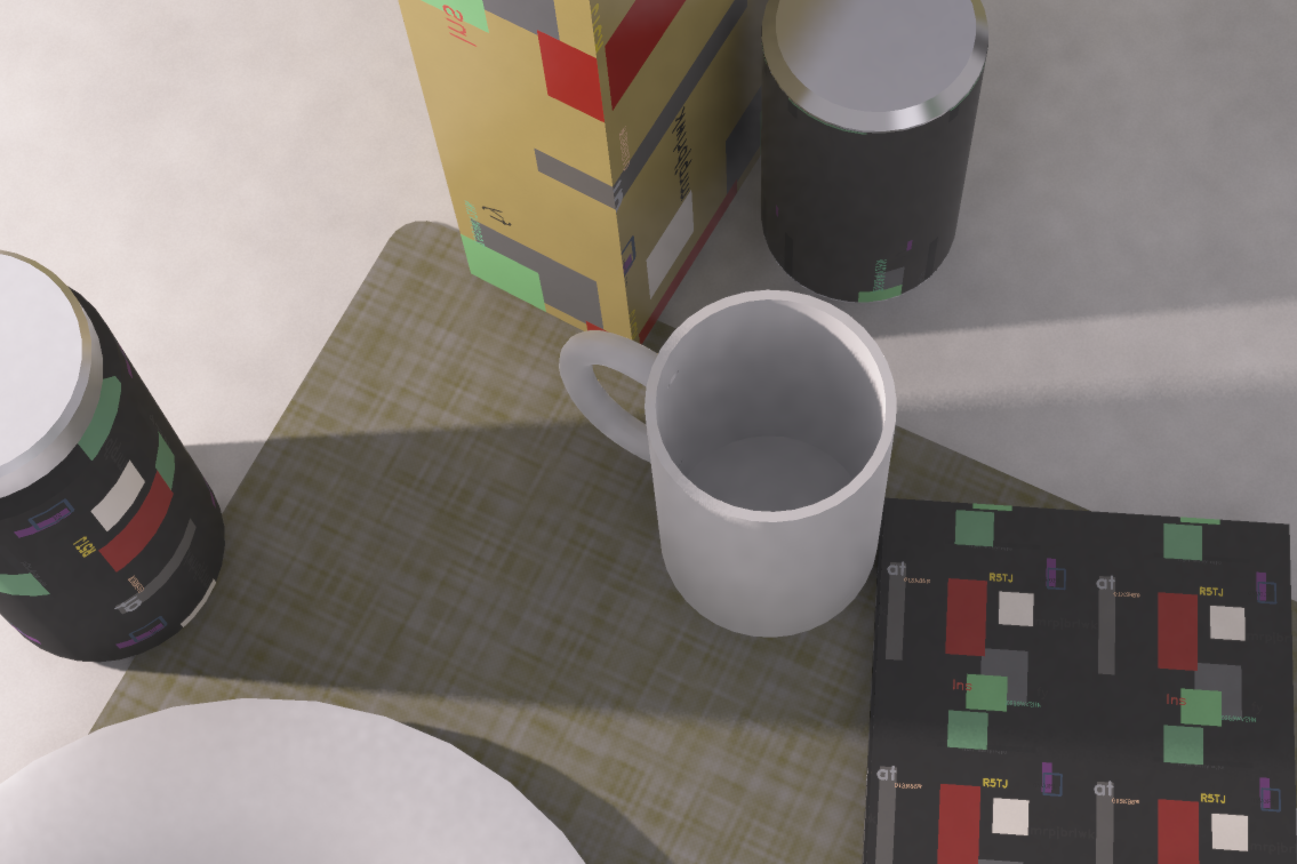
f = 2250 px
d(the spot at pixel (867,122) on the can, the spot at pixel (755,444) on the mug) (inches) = 5.1
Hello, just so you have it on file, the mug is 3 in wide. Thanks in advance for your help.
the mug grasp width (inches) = 3
